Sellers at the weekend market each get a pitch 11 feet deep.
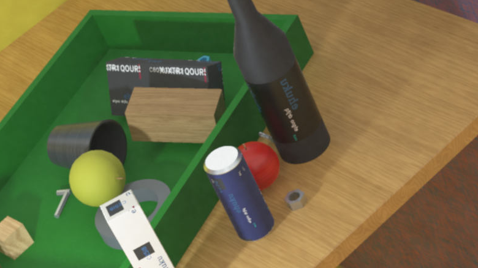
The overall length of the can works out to 0.5 feet.
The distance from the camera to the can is 6.7 feet.
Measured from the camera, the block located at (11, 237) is 7.3 feet away.
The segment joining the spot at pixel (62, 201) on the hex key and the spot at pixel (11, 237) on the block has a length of 0.3 feet.
